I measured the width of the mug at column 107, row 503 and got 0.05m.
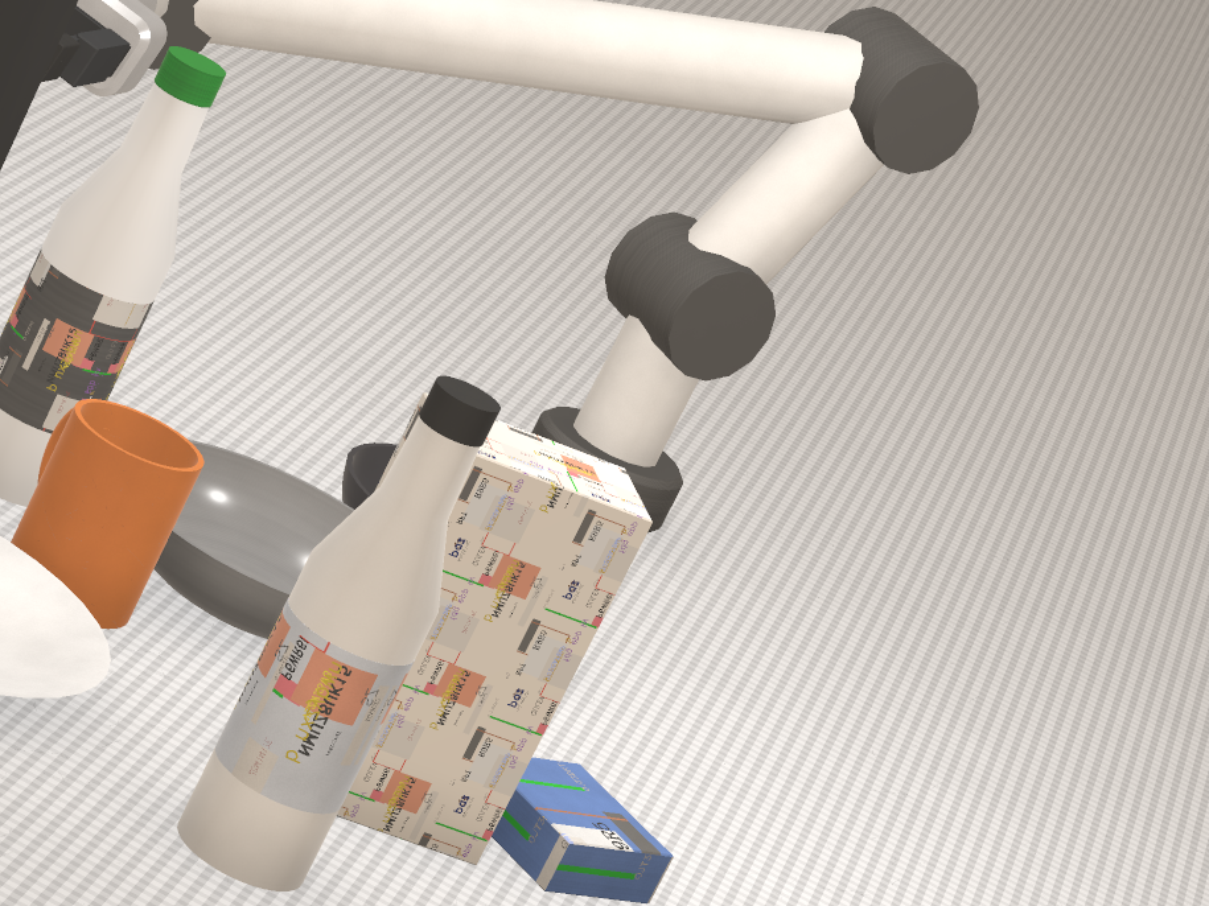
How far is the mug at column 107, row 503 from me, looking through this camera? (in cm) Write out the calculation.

Real size: about 5.0 cm (your figure)
Edges: (38, 480), (165, 541)
Size in the image = sqrt((165 - 38)^2 + (541 - 480)^2) = 141 px
Focal length: about 5270 px
Distance from the camera = focal length * real size / size in the image = 5270 * 5.0 / 141 = 186.9 cm
